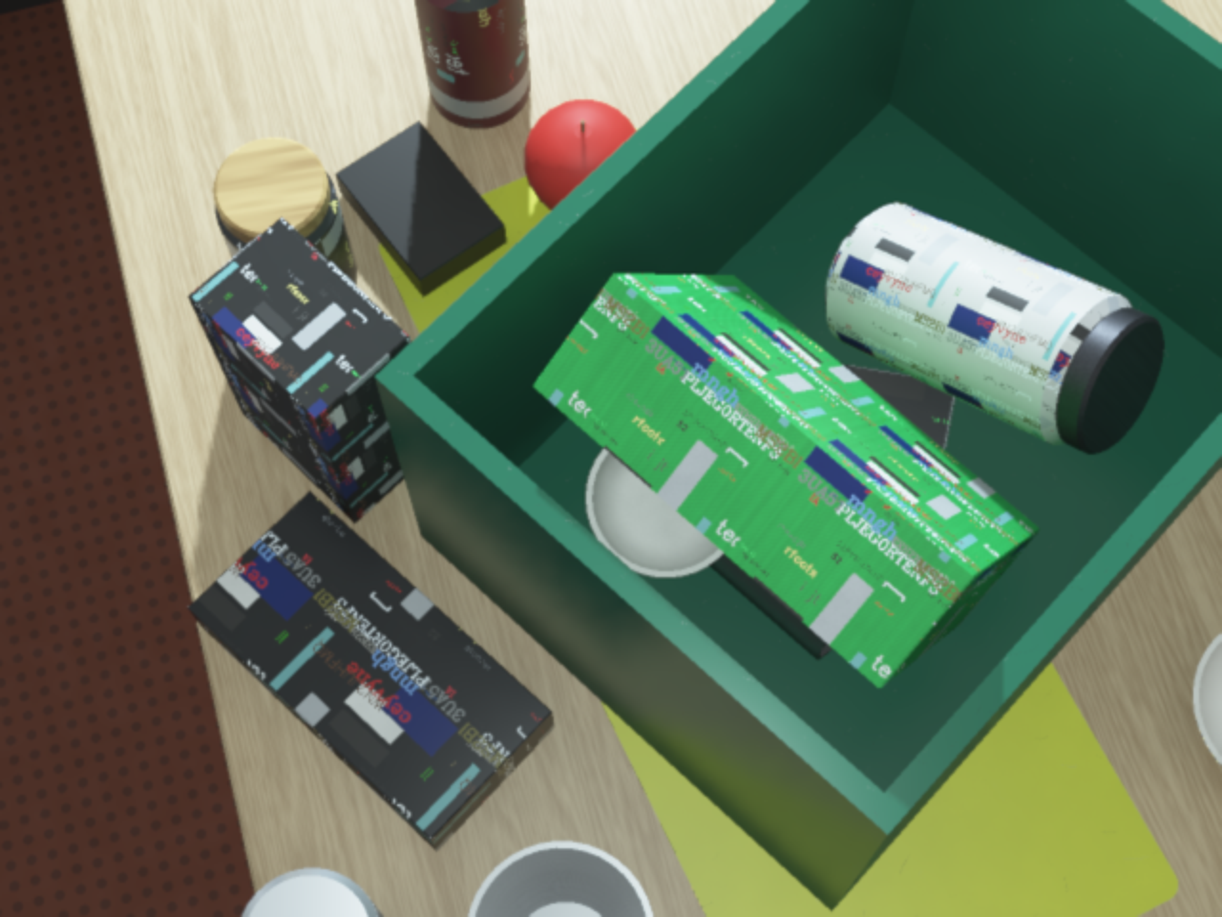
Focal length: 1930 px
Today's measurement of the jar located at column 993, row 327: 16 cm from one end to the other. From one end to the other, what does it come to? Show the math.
Physical size = 16.0 cm (from the question)
Answer: 16.0 cm
